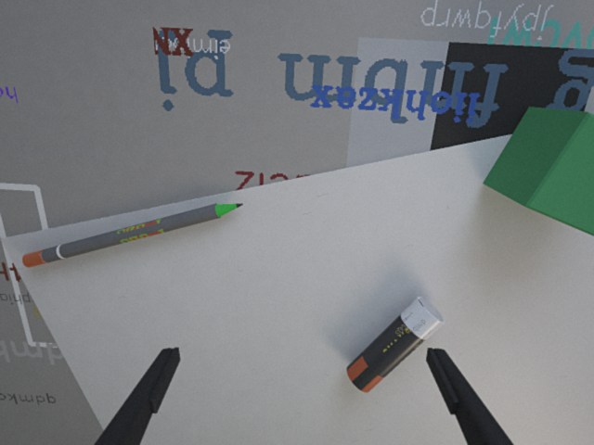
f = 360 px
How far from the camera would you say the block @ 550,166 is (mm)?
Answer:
159 mm.
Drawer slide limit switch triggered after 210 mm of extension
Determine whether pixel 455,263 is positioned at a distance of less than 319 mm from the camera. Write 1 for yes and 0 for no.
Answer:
1
